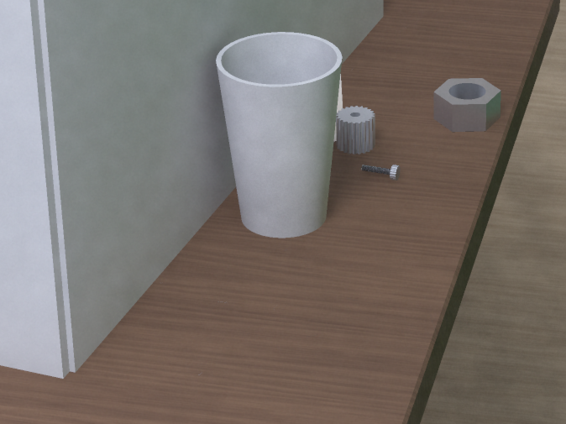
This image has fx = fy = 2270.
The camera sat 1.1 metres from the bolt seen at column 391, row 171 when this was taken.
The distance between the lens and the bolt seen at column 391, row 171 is 1.1 metres.
